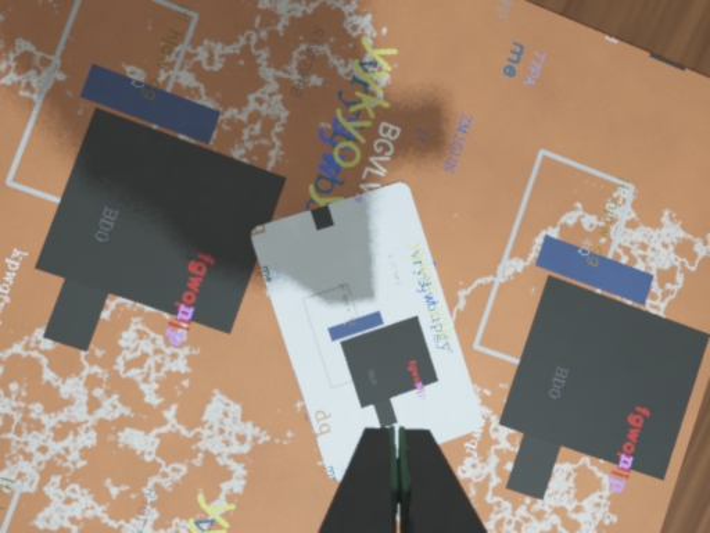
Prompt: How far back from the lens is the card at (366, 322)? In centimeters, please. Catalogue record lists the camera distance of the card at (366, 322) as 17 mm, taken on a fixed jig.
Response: 17 mm can't be right. It looks like about 17.4 centimeters.

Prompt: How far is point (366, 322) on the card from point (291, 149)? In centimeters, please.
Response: 6.1 centimeters

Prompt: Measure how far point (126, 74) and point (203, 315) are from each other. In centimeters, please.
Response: 8 centimeters

